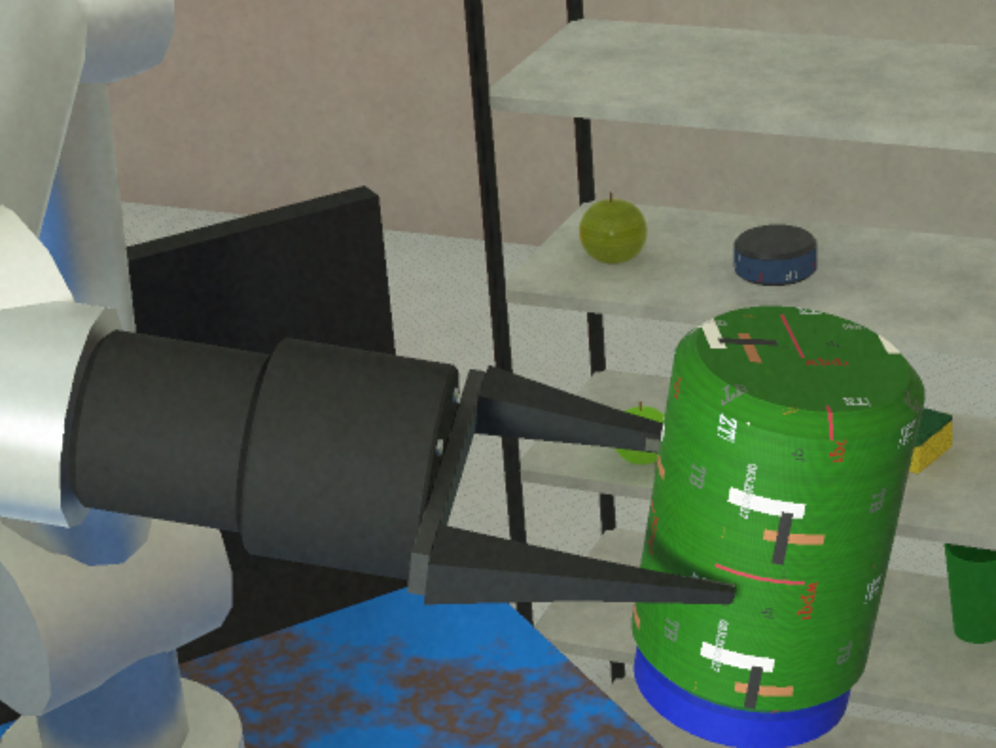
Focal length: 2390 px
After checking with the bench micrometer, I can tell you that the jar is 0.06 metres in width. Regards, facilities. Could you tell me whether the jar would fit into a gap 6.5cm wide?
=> Yes.
